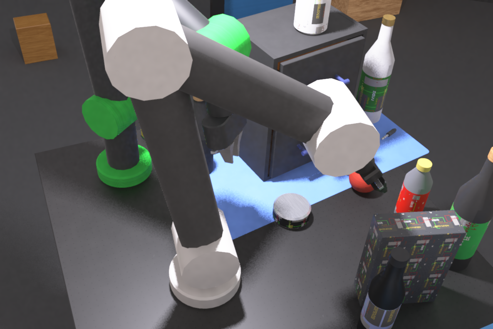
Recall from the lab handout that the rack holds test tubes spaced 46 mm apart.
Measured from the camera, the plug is 1478 mm away.
